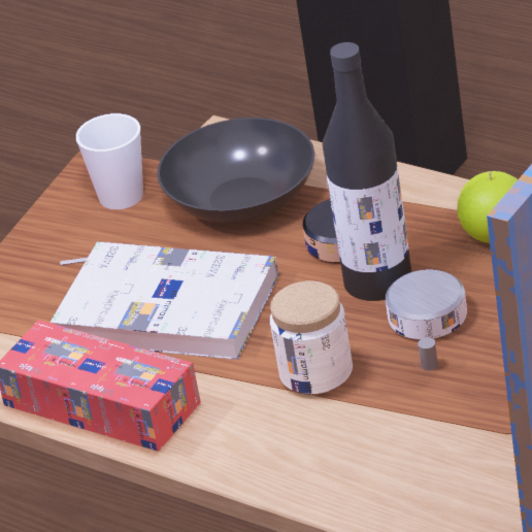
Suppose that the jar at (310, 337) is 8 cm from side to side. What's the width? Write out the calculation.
Actual span = 8.0 cm (as stated)
No estimate is needed, so the answer is 8.0 cm.
